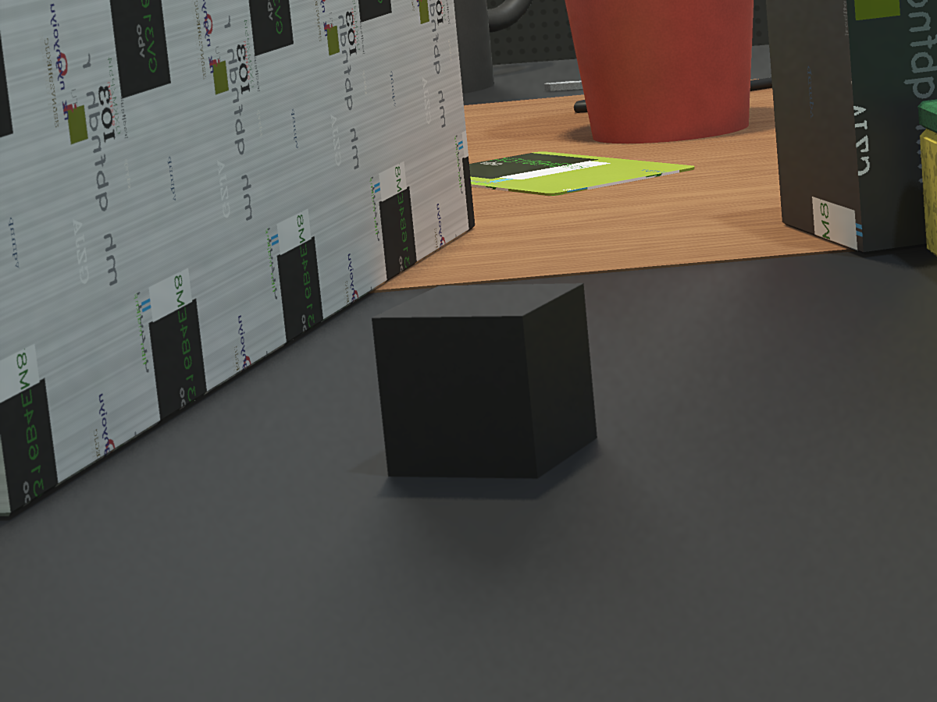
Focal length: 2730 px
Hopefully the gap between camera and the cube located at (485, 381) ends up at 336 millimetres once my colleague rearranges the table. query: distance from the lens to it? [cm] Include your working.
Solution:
True size: about 4.0 cm
Opposite edges: (379, 391), (591, 373)
Size in the image = sqrt((591 - 379)^2 + (391 - 373)^2) = 213 px
Distance from the camera = focal length * true size / size in the image = 2730 * 4.0 / 213 = 51.3 cm
